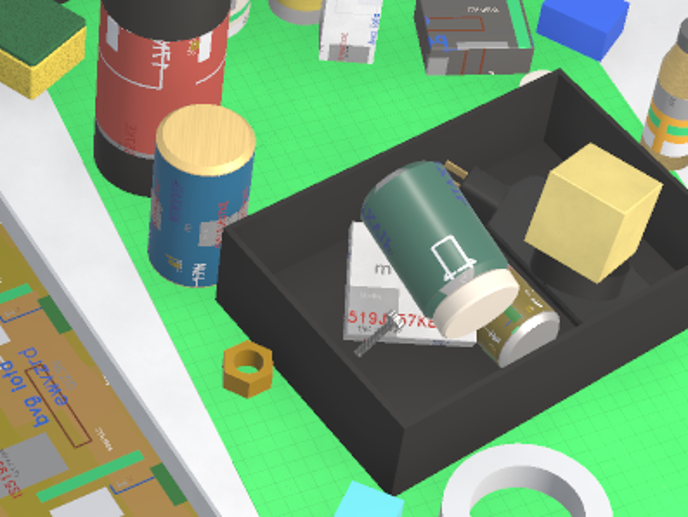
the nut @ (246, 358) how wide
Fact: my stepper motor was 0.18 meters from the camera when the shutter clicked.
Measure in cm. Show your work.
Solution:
Depth ≈ 162.6 cm
Opposite edges: (222, 369), (272, 369)
Size in pixels = 272 − 222 = 50 px
Focal length ≈ 2440 px
Actual size = depth × size in pixels ÷ focal length = 162.6 × 50 ÷ 2440 = 3.3 cm
